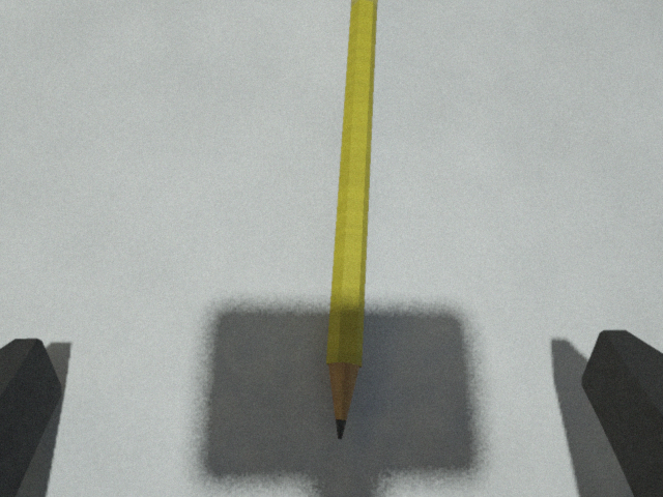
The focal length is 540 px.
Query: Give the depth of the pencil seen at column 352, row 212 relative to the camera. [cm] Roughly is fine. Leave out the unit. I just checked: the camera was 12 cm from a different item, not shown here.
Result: 12
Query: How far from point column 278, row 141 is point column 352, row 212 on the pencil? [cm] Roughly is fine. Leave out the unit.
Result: 3
